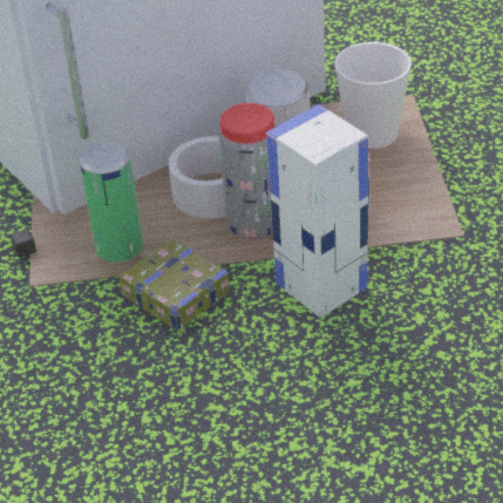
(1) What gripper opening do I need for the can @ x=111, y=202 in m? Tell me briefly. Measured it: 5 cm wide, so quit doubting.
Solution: Measured across, the can @ x=111, y=202 comes to 0.05m.
